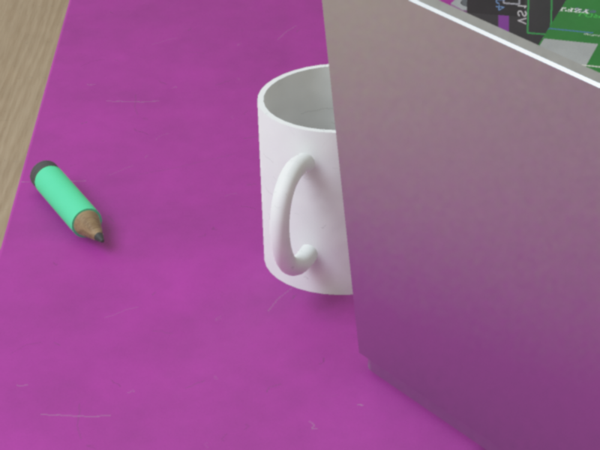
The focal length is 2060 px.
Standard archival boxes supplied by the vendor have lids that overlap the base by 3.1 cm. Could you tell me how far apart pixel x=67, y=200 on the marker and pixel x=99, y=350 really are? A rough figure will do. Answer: 14 cm
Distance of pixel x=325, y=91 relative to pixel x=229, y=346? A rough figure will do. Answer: 16 cm
